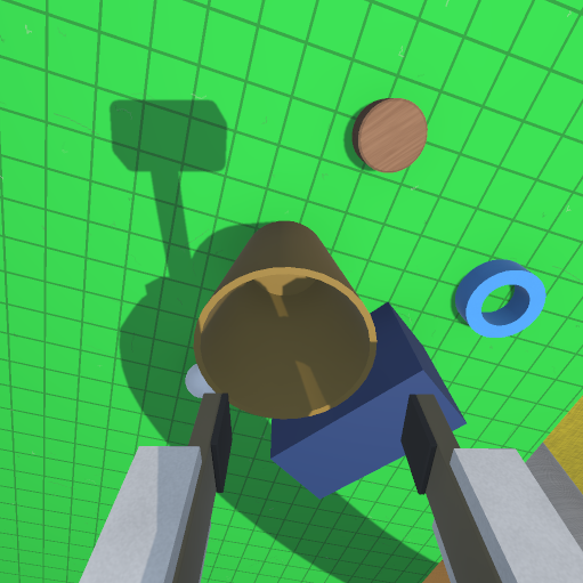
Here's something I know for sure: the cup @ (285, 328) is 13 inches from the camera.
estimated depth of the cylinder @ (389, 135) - 11.2 inches
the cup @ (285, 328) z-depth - 13 inches
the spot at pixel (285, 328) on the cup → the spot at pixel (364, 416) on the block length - 3.8 inches
